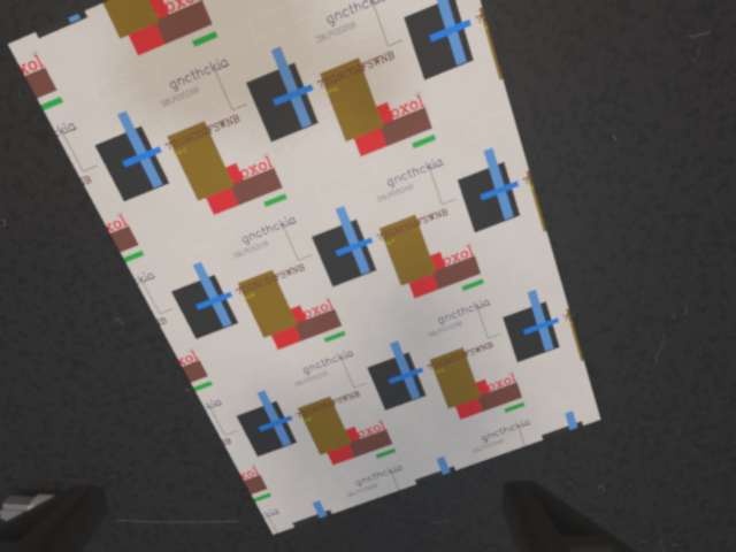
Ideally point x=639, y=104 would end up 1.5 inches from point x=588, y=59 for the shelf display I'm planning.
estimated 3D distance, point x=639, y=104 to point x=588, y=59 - 1.4 inches
